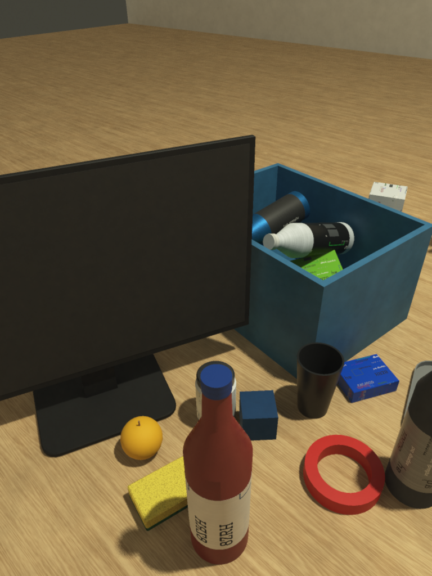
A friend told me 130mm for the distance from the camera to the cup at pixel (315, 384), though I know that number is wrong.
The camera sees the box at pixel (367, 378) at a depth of 787mm.
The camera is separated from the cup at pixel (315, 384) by 695mm.
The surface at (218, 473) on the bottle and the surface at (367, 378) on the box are 414mm apart.
